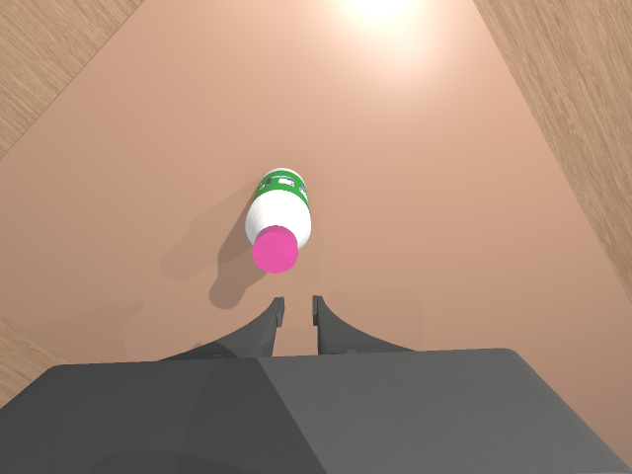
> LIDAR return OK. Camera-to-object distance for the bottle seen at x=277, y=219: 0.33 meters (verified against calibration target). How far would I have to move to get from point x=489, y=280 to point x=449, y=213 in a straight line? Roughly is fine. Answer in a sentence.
I get 0.16 meters.
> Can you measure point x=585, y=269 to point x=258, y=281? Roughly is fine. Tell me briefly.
0.58 meters
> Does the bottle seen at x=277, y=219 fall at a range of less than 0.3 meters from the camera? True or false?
False
